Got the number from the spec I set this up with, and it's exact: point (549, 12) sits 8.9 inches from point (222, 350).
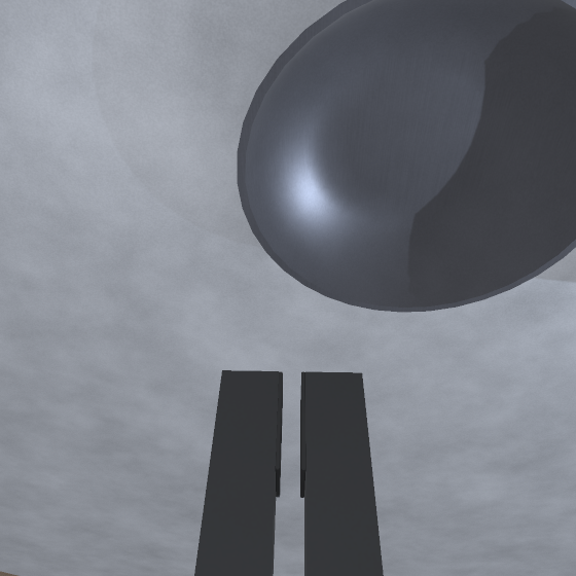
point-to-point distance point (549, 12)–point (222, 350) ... 8.9 inches
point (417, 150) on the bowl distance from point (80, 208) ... 5.9 inches
